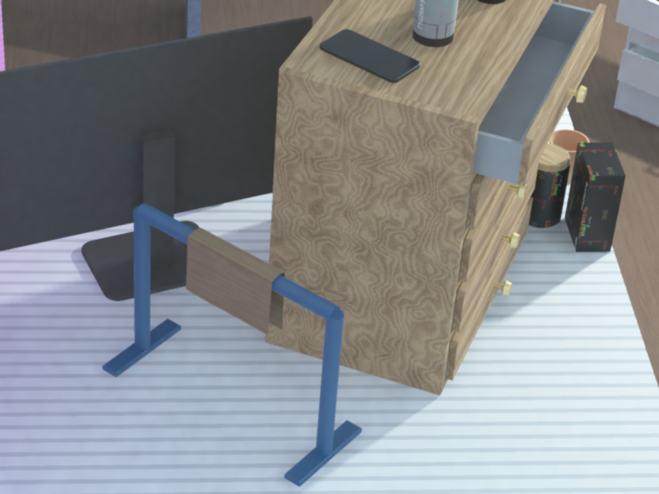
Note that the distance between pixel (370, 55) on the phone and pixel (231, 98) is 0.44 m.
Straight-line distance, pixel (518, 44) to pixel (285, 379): 0.78 m.
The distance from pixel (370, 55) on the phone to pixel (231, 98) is 0.44 m.
